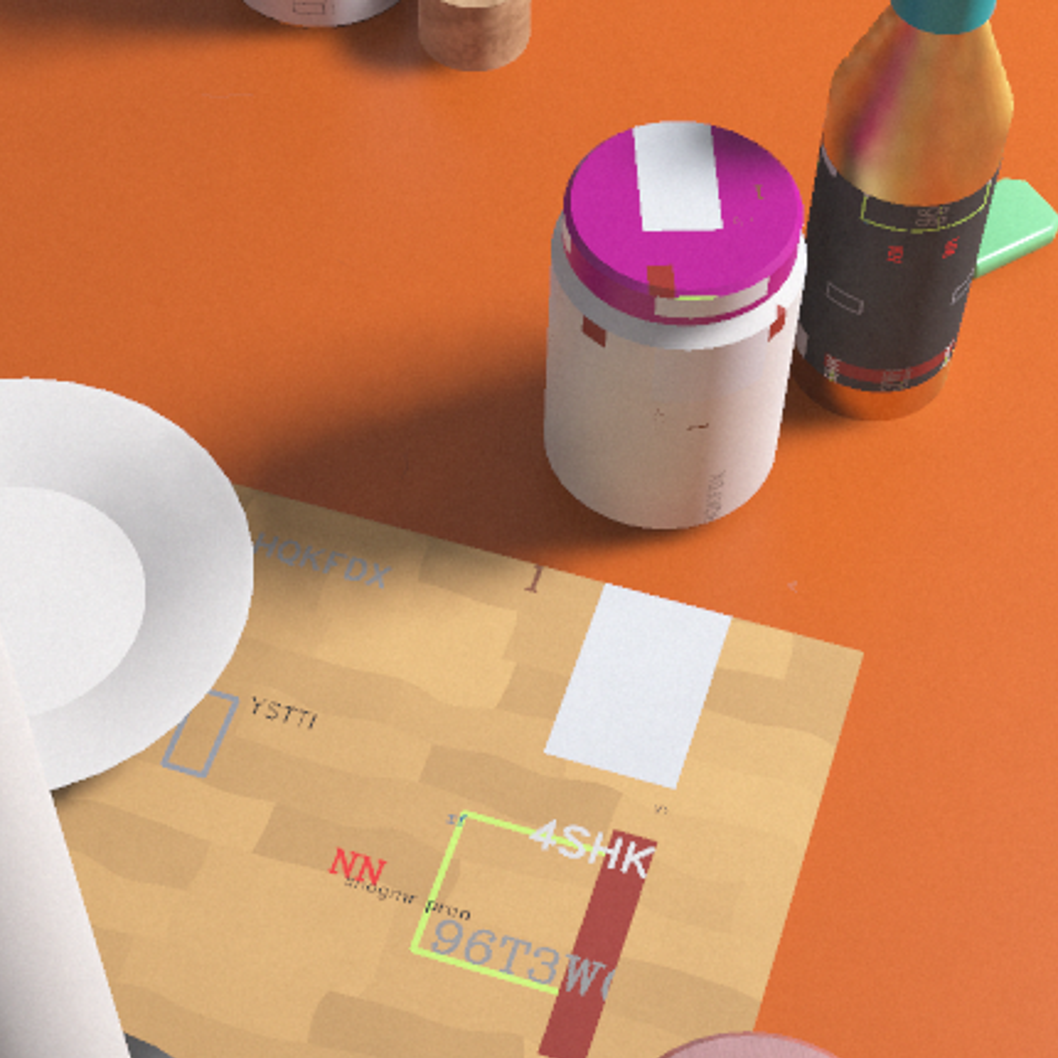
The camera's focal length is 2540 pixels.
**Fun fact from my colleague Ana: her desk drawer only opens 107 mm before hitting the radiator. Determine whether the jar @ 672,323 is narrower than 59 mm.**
No

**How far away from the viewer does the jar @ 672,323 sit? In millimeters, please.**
723 mm

